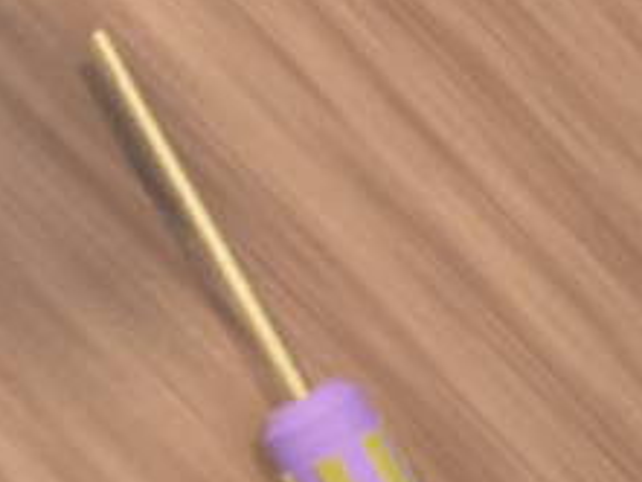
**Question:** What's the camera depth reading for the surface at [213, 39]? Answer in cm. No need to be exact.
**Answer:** ~26 centimetres

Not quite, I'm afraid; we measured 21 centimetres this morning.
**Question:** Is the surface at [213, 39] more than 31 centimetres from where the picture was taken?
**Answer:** no

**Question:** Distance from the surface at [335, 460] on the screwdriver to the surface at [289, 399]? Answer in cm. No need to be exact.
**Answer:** ~2 centimetres

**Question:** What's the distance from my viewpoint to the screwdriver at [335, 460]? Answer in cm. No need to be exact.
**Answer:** ~18 centimetres

